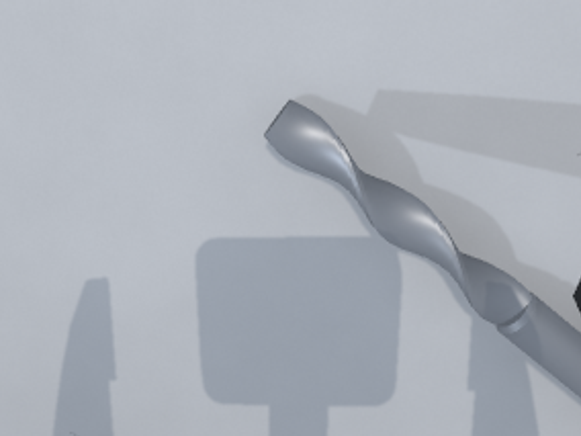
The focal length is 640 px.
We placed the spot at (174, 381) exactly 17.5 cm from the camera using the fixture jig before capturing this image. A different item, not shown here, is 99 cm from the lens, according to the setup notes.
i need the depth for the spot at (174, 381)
17.5 cm

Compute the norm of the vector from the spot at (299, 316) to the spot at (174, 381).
4 cm

